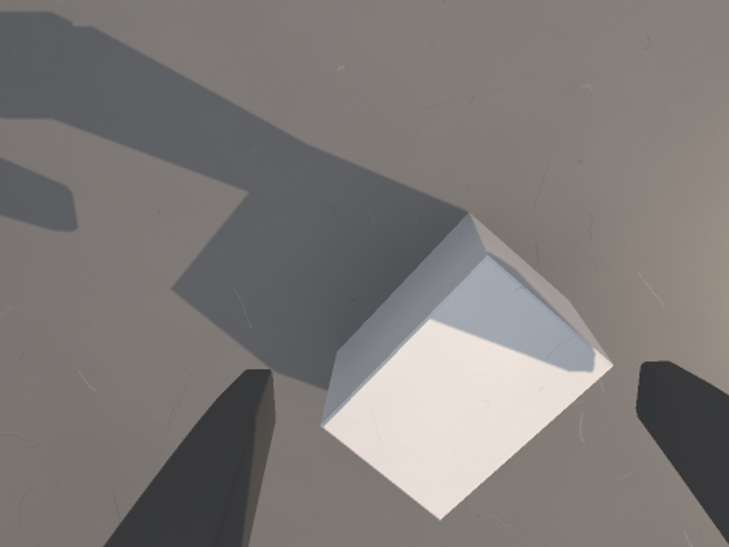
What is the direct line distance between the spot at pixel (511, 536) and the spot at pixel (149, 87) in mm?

183 mm

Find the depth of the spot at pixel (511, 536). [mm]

226 mm

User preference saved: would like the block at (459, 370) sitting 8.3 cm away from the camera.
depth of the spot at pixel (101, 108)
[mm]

190 mm

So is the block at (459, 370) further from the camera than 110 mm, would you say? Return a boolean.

true

